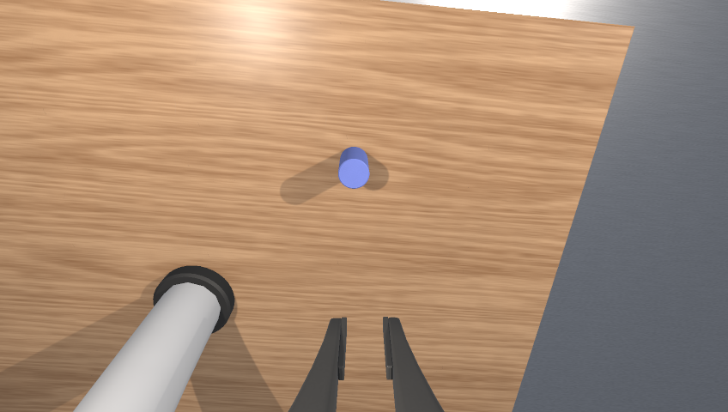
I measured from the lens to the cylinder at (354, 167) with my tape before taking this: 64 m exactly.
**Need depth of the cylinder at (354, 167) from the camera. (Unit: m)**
About 0.362 m, going by the photo. Is 64 m a typo?

